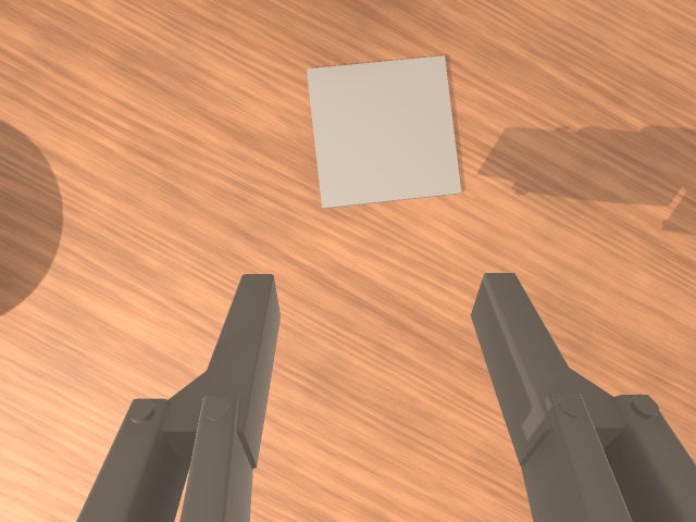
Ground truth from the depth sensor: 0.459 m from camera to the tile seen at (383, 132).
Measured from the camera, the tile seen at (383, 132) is 0.459 m away.
